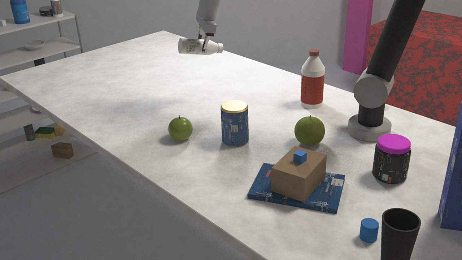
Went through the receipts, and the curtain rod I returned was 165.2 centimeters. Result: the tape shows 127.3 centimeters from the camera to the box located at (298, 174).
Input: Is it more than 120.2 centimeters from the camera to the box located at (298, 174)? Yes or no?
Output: yes
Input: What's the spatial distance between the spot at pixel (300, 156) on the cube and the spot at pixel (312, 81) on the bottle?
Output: 52.3 centimeters
